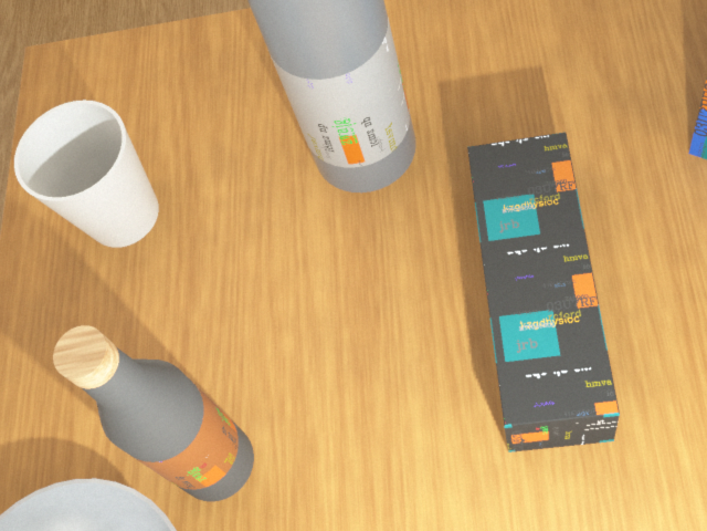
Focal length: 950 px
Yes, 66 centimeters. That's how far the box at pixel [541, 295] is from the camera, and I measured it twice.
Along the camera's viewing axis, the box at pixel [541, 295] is 66 centimeters out.
